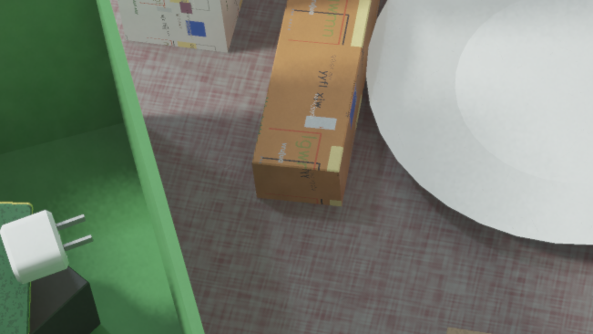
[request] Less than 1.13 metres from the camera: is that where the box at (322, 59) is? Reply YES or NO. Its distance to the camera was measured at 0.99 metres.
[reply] YES
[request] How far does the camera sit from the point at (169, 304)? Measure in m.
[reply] ~0.95 metres
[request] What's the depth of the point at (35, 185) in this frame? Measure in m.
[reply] ~0.99 metres
